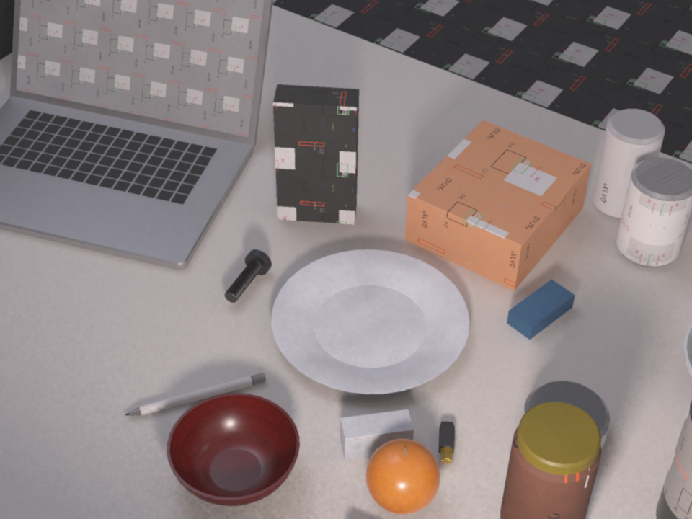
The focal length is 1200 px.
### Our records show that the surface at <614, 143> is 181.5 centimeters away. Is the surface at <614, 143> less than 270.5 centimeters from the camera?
yes

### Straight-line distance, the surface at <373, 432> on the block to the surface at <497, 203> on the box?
43.6 centimeters

